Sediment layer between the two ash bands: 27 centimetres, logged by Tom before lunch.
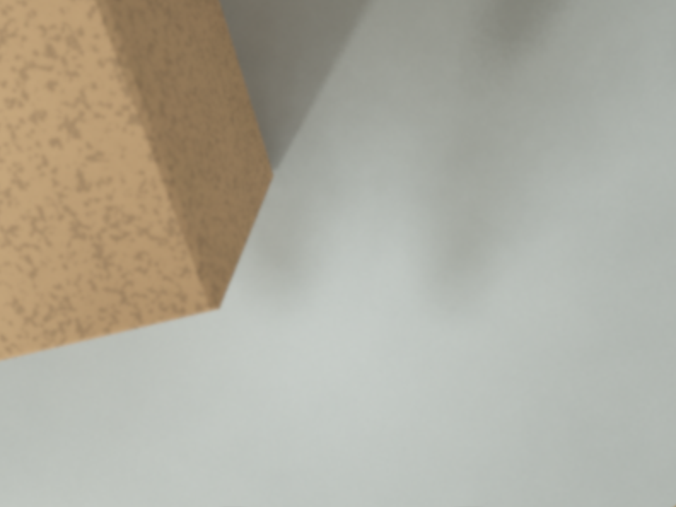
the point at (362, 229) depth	15.1 centimetres
